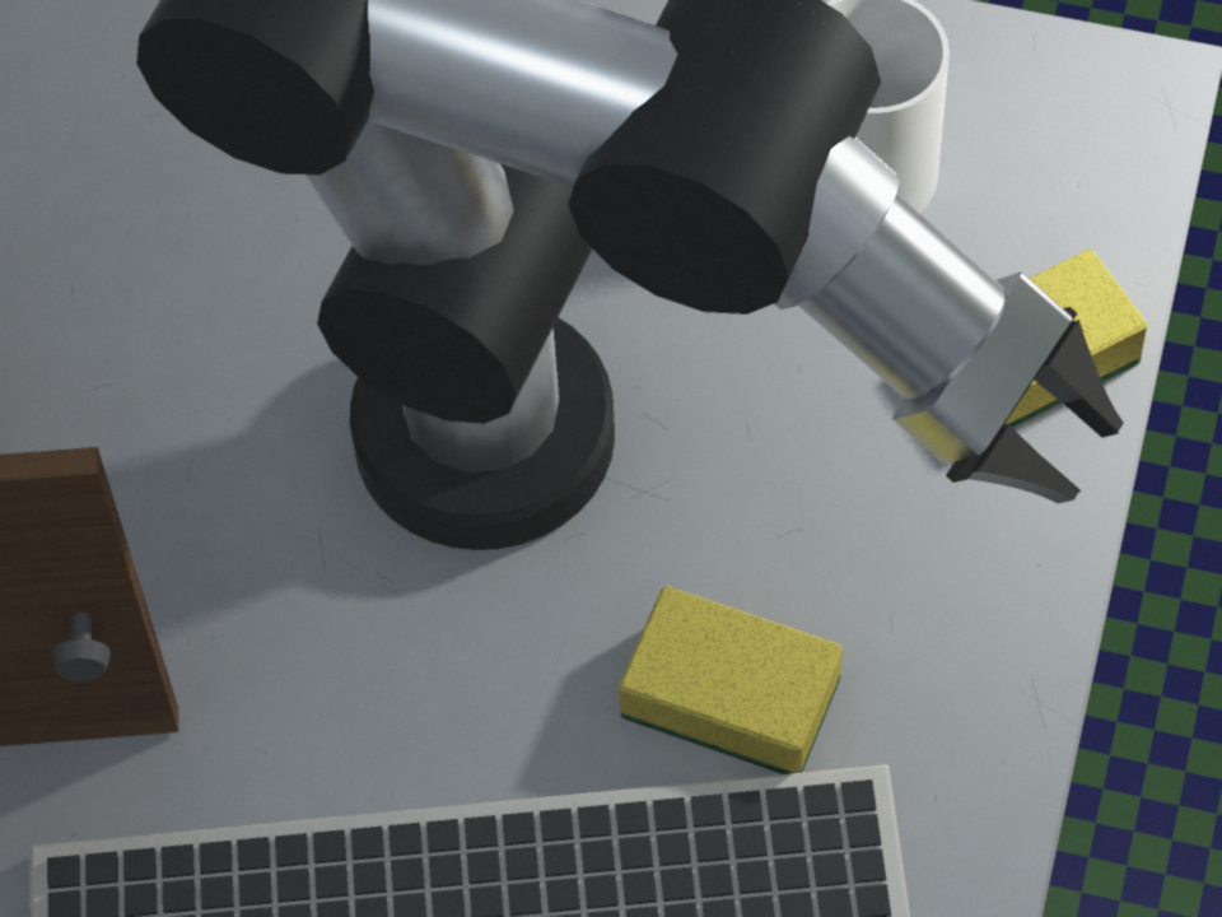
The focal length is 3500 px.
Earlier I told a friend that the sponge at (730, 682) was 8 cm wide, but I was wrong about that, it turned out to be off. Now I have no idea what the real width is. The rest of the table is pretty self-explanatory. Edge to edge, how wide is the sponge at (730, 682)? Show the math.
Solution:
Depth ≈ 177.7 cm
Endpoints: (707, 746), (752, 615)
Apparent span = sqrt((752 - 707)^2 + (746 - 615)^2) = 139 px
True span = depth * apparent span / focal length = 177.7 * 139 / 3500 = 7.1 cm
